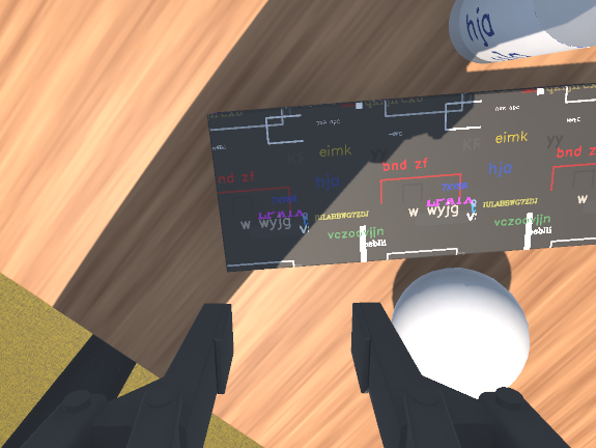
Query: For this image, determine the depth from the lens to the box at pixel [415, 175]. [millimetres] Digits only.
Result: 226
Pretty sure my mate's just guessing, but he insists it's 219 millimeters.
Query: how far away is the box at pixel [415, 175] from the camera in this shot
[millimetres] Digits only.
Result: 226
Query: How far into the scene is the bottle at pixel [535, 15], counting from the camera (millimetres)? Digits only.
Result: 161
